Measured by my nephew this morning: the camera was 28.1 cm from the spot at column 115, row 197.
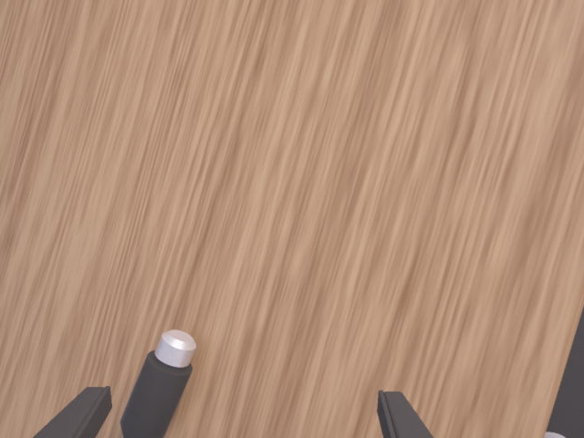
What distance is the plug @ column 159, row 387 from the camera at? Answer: 23.1 cm.
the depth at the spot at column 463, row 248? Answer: 20.5 cm.
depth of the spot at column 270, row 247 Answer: The depth is 24 cm.
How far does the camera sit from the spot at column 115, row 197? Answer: Depth: 28.1 cm.
